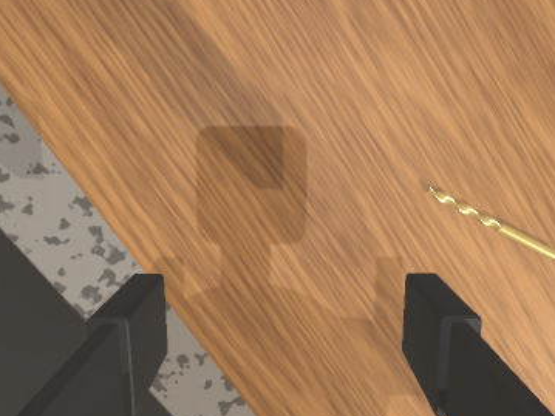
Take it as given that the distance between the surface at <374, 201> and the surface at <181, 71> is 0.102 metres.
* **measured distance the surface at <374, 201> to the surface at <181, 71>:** 0.102 metres
